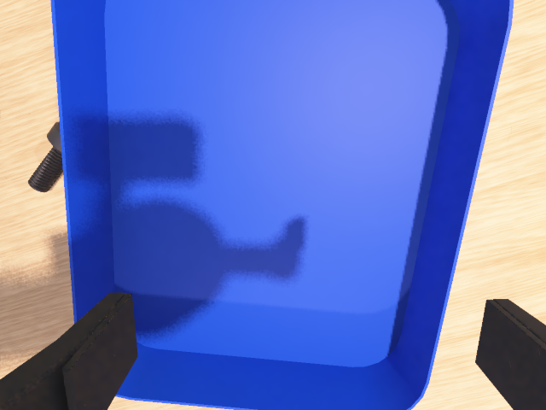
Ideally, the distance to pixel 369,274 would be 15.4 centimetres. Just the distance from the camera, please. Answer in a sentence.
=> I'd say 29.6 centimetres.
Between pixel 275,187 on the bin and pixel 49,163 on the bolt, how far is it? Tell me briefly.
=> approx 17.1 centimetres
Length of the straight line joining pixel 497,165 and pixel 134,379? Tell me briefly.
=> 33.6 centimetres
